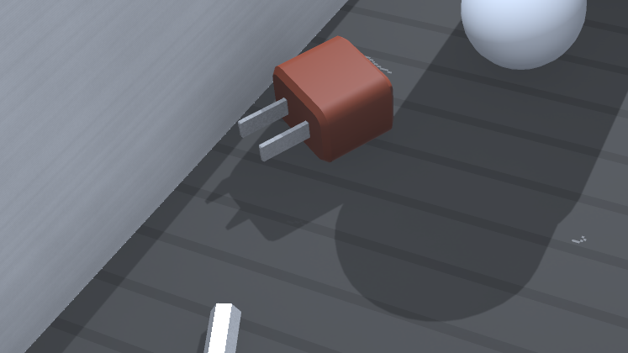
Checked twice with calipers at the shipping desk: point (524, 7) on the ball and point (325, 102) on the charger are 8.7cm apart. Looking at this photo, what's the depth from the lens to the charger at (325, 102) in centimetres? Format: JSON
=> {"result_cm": 39.7}
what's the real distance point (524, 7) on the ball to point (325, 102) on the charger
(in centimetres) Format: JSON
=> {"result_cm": 8.7}
